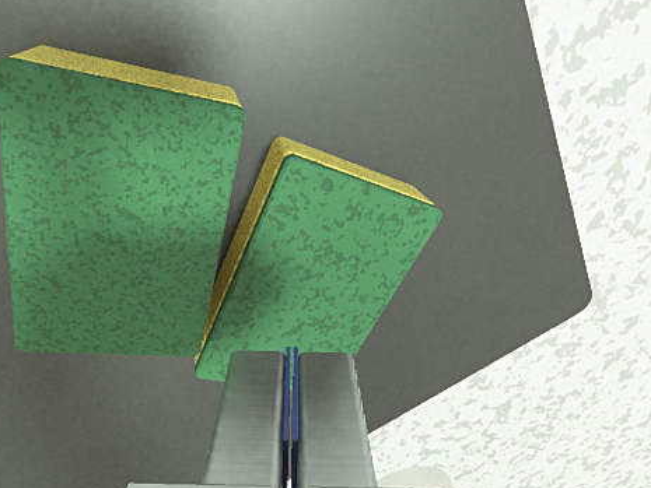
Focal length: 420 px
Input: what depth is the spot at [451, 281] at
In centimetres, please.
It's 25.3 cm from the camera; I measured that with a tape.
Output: 25.3 cm.
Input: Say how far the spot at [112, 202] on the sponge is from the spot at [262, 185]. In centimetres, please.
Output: 6 cm.
